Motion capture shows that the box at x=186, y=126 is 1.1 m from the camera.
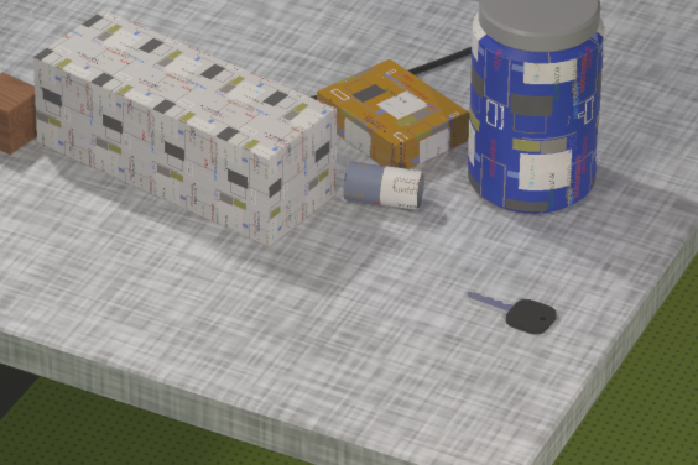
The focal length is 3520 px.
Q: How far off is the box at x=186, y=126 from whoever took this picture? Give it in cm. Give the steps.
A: Distance = 110.0 cm (your figure)
Answer: 110.0 cm
